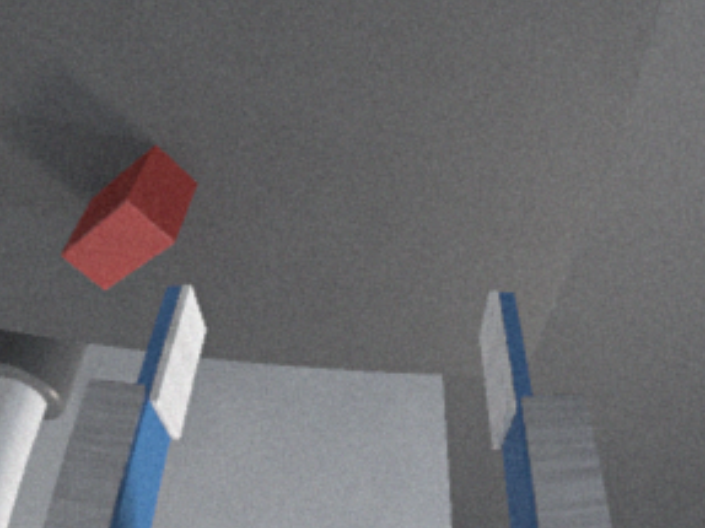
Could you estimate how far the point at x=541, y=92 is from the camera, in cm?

26

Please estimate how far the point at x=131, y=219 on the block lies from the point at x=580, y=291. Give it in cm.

148

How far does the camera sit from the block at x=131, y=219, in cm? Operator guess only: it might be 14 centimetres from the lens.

26.5

